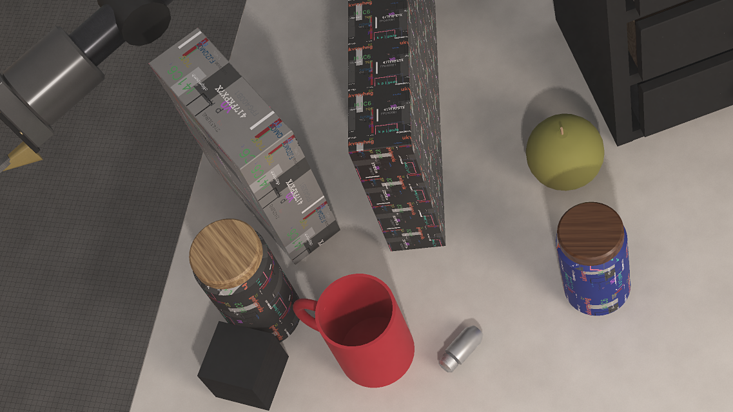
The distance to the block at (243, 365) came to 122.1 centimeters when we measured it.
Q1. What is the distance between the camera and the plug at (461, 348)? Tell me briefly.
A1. In camera coordinates, the plug at (461, 348) has a depth of 122.5 centimeters.

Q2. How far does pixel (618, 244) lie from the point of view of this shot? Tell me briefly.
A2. The depth of pixel (618, 244) is 113 centimeters.

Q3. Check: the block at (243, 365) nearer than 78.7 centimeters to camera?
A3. no

